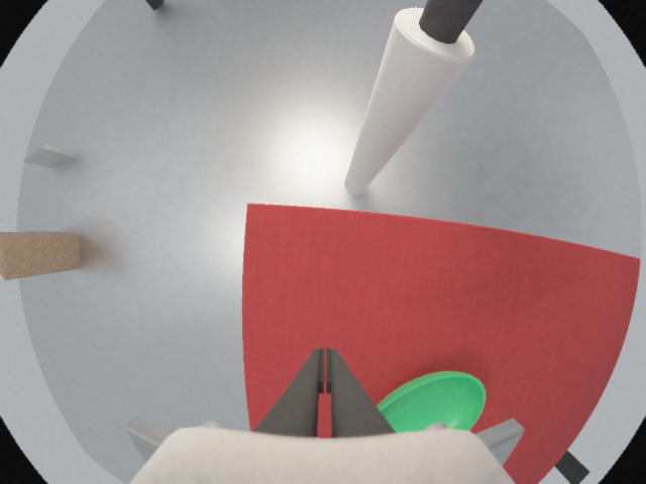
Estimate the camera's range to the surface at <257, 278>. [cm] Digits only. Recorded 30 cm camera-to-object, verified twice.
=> 30
